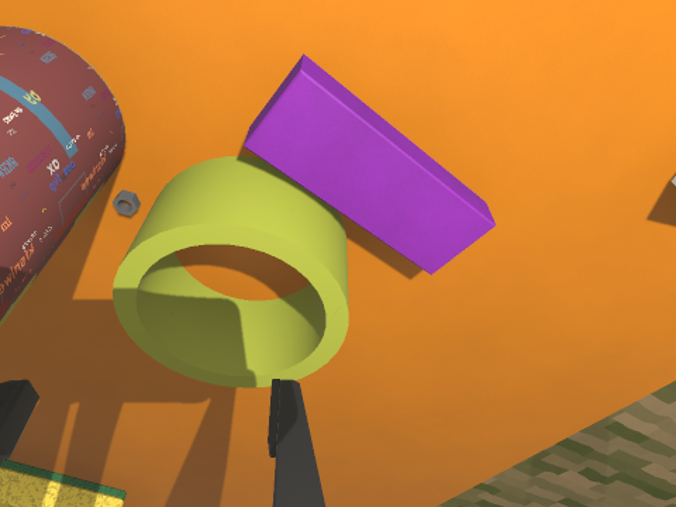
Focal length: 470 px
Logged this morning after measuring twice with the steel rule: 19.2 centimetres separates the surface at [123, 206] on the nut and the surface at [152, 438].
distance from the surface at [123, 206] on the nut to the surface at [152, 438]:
19.2 centimetres
